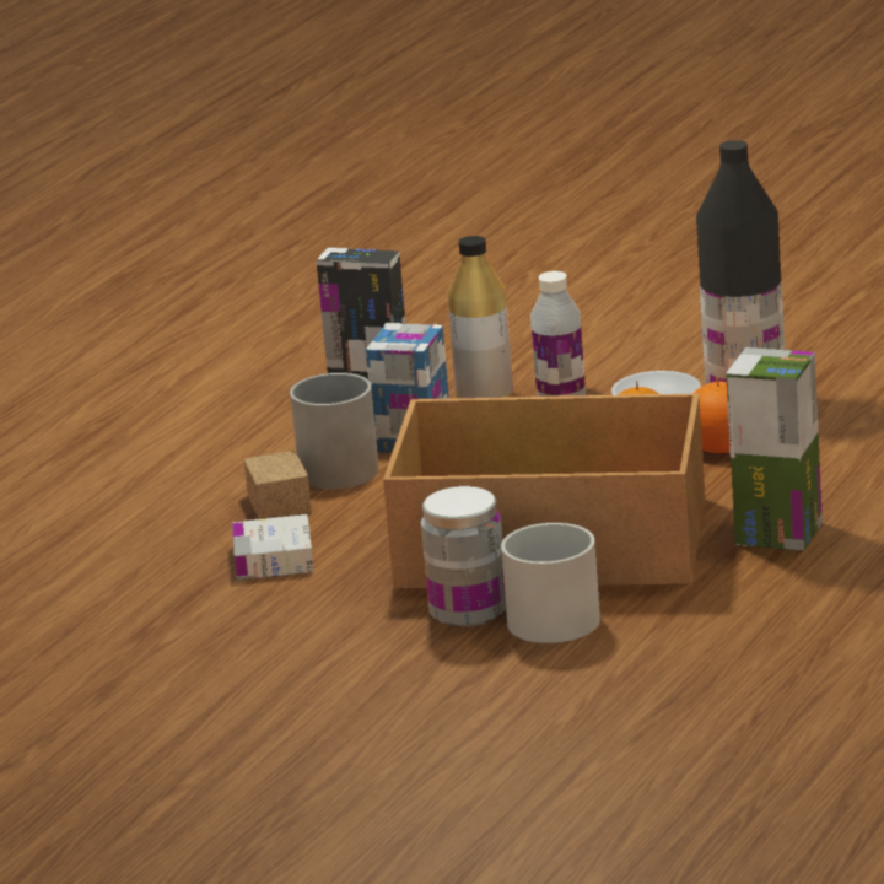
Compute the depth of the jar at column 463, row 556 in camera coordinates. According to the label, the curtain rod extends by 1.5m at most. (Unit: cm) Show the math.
Actual size ≈ 7.4 cm
Edge pixels: (425, 560), (501, 553)
Size in pixels = √((501 - 425)² + (560 - 553)²) = 76 px
Focal length ≈ 3770 px
Distance from the camera = focal length × actual size / size in pixels = 3770 × 7.4 / 76 = 367.1 cm
